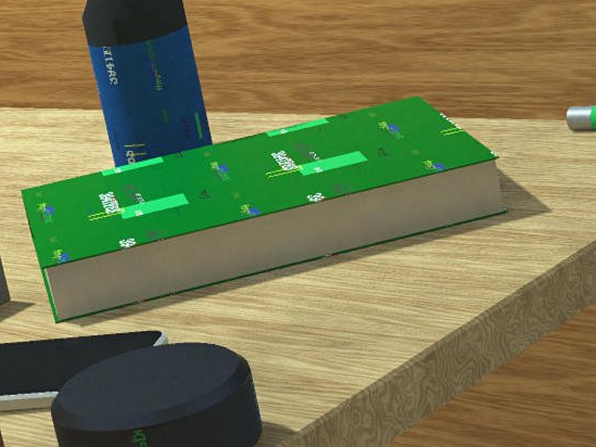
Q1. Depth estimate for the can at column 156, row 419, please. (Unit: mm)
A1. 794 mm.

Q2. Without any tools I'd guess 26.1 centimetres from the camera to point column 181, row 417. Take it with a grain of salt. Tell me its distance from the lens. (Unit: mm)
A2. 795 mm.

